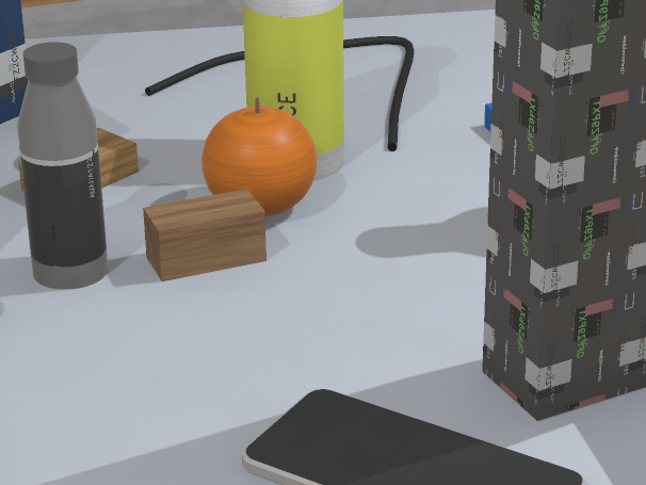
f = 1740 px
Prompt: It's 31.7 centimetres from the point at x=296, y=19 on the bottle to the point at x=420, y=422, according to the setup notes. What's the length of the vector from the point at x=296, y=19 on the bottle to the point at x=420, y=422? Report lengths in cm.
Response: 31.7 centimetres

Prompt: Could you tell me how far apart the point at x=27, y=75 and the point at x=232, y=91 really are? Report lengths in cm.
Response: 32.1 centimetres

